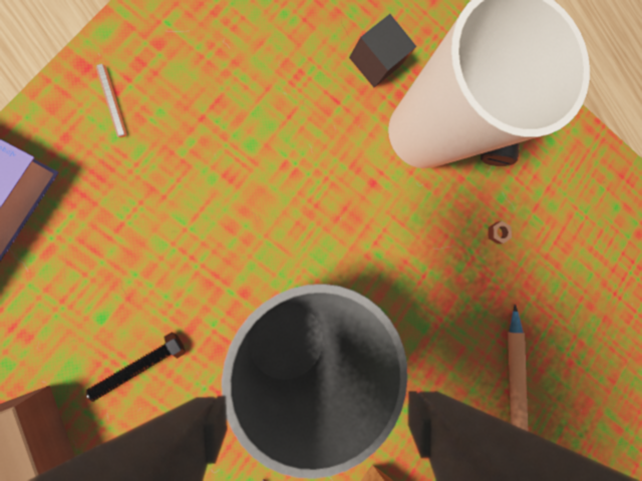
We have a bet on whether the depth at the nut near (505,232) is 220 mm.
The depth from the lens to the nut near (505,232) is 287 mm.
